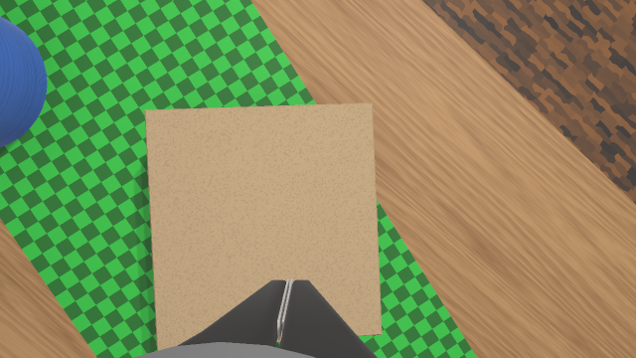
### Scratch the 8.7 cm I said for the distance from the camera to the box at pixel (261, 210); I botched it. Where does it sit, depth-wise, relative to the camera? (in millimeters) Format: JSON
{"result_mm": 207}

